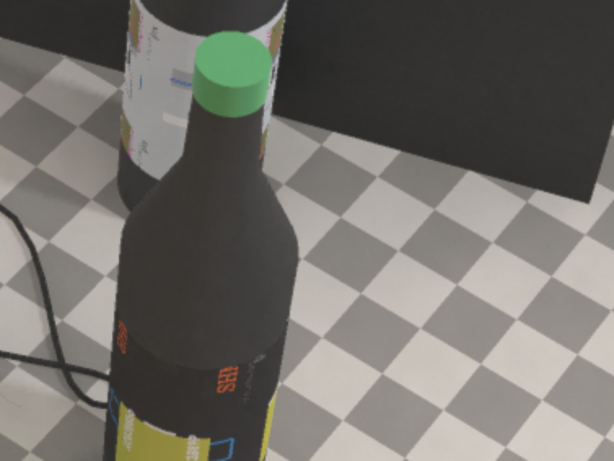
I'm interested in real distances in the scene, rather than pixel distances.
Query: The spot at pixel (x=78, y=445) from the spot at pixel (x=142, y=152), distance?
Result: ~15.7 centimetres.
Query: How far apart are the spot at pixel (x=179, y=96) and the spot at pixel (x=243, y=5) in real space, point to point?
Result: ~6.9 centimetres.
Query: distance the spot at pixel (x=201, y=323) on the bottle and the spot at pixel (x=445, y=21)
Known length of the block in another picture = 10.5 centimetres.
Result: ~30.4 centimetres.
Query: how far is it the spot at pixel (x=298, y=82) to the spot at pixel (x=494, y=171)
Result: ~11.7 centimetres.
